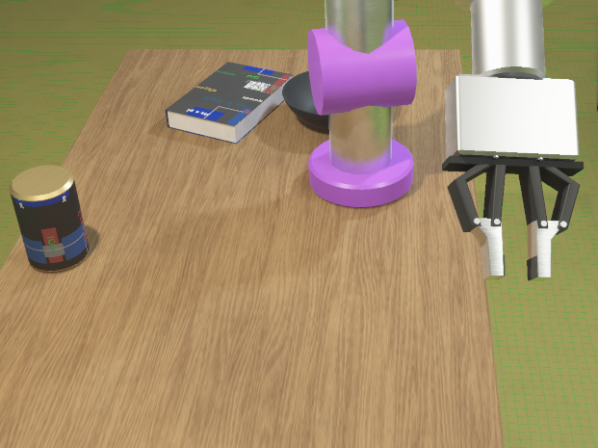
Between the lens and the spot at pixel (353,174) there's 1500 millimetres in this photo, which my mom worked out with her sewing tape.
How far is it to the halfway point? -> 750 millimetres.
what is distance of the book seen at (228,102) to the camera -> 1737 millimetres.
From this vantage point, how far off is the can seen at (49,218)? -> 1333 millimetres.
